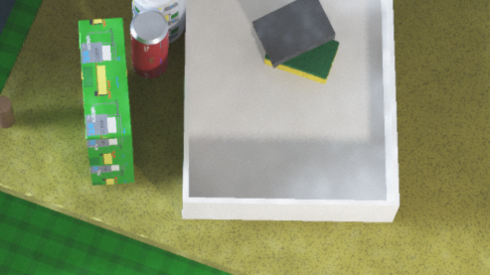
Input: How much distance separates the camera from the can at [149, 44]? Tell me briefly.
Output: The camera is separated from the can at [149, 44] by 2.27m.
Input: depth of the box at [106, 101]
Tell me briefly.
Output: Seen from the camera, the box at [106, 101] lies at a depth of 2.17m.
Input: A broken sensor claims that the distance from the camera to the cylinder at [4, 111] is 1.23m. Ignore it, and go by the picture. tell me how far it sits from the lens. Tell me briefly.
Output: The distance from the camera to the cylinder at [4, 111] is 2.3m.
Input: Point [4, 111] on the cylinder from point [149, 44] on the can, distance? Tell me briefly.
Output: From point [4, 111] on the cylinder to point [149, 44] on the can it is 0.23m.
